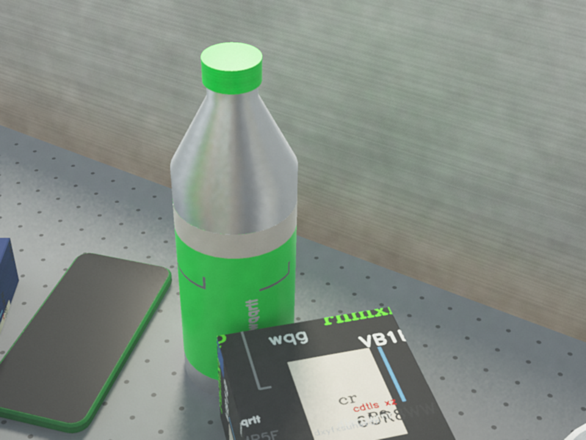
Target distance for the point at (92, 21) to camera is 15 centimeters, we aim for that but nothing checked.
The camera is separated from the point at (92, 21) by 77.4 centimeters.
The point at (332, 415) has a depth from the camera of 45.9 centimeters.
